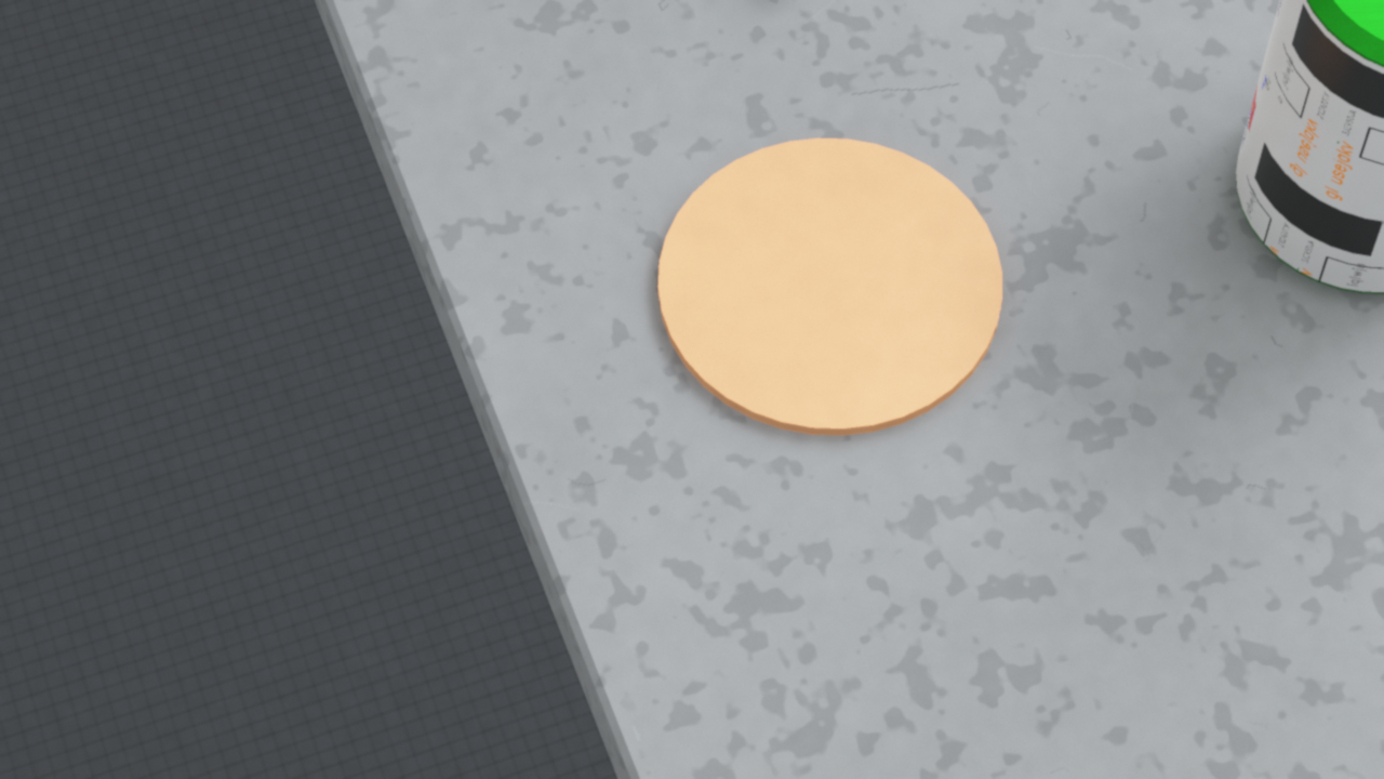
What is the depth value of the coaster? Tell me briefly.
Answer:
Roughly 0.854 metres.
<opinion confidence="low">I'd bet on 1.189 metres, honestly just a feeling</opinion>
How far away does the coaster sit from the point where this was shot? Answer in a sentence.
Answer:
The depth is 0.854 metres.
